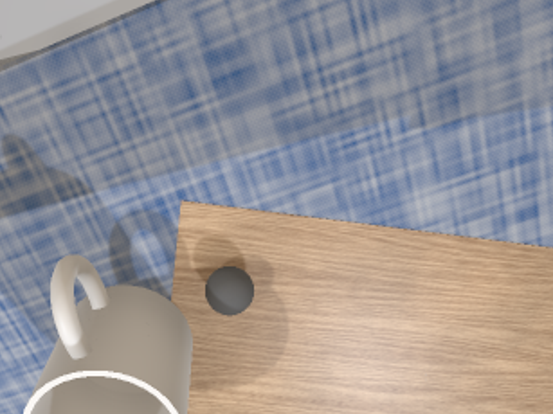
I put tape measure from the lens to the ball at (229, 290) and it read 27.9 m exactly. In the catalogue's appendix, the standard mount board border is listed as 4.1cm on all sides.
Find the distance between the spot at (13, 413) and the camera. 31.9cm
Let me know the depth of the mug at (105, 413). 29.5cm
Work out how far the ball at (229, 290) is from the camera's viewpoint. Roughly 27.9cm. The 27.9 m figure must have the wrong number or unit.
